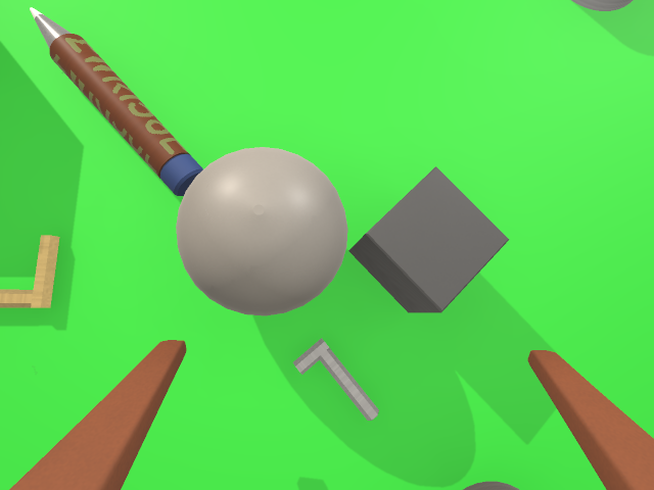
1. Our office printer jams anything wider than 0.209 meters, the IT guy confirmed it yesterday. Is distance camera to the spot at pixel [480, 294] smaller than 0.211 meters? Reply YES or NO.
YES
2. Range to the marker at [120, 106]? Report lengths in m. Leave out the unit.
0.144
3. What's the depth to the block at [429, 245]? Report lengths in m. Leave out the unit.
0.125
